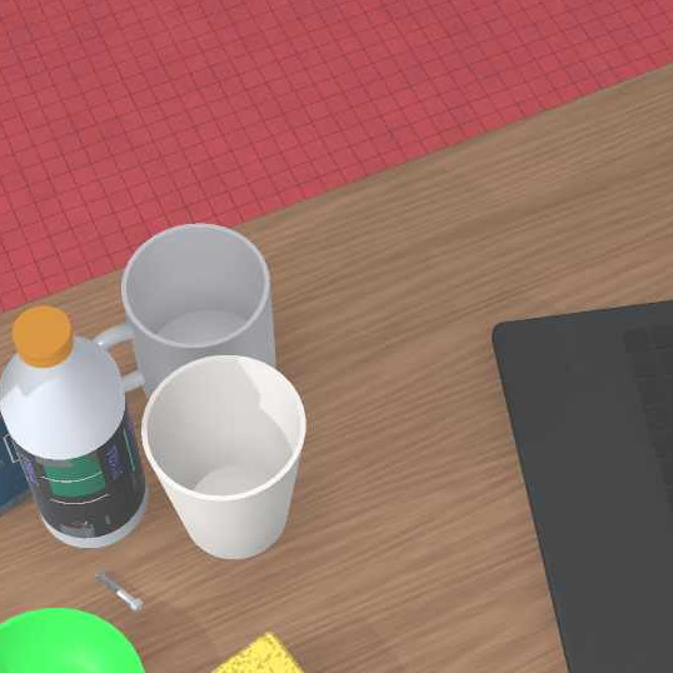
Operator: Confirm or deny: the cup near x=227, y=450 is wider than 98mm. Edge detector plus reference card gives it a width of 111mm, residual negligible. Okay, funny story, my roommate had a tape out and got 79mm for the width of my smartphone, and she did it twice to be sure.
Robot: yes
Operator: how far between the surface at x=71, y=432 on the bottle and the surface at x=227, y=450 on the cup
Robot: 191mm
